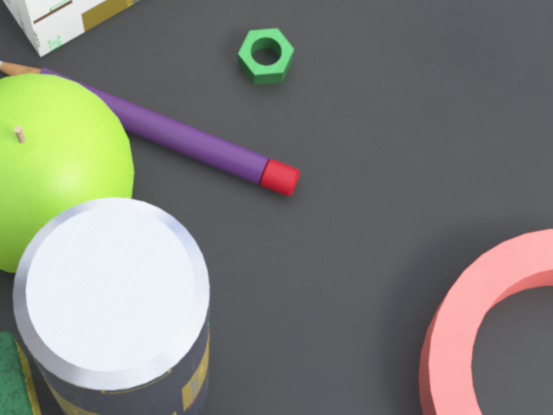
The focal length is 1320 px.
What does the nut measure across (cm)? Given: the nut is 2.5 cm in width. 2.5 cm
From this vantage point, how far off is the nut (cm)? The camera is 61.4 cm from the nut.
